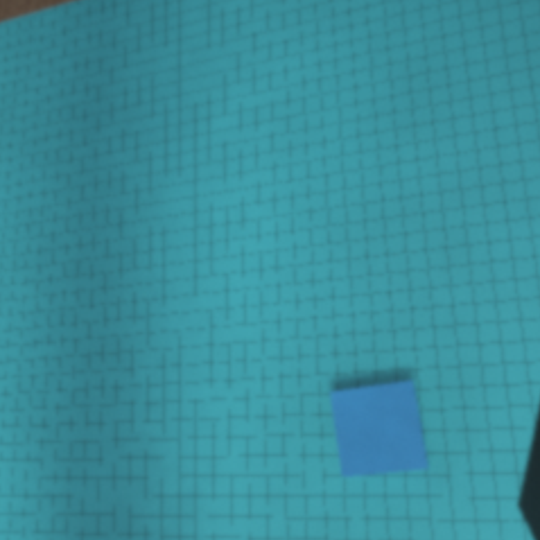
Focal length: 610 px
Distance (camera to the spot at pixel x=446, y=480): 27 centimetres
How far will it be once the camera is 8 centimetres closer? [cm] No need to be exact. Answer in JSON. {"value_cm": 19}
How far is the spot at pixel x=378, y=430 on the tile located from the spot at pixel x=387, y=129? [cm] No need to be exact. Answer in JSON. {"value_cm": 15}
